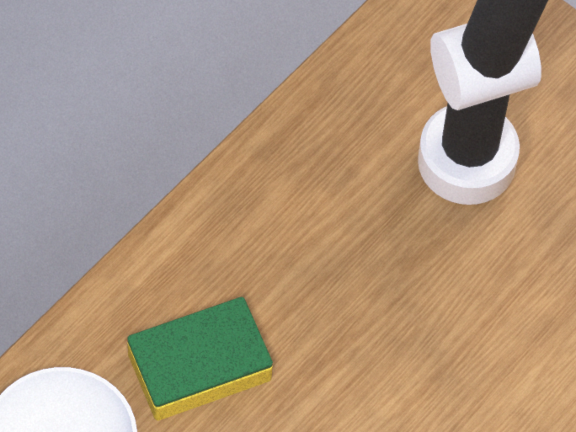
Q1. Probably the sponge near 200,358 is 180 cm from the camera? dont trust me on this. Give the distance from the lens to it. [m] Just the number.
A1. 2.05

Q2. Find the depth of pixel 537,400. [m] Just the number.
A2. 2.08

